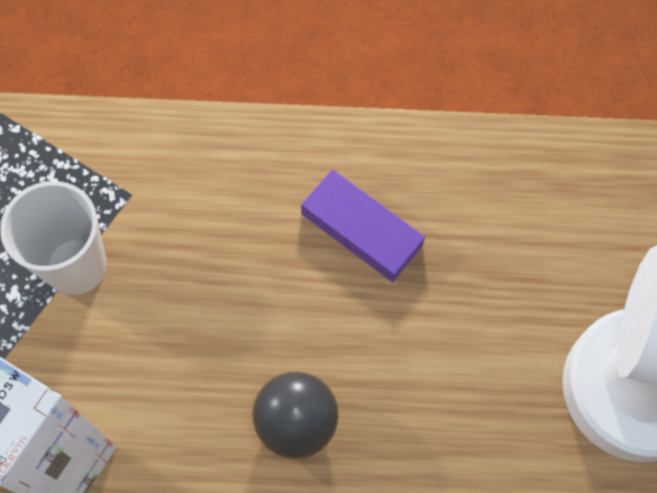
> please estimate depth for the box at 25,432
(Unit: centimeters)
61.4 centimeters
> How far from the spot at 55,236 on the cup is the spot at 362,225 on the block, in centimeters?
25.7 centimeters
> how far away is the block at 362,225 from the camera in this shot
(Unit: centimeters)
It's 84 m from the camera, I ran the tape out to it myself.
About 84.5 centimeters, going by the photo. Is 84 m a typo?
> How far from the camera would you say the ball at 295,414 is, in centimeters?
74.4 centimeters
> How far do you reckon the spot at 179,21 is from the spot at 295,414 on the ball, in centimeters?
141 centimeters
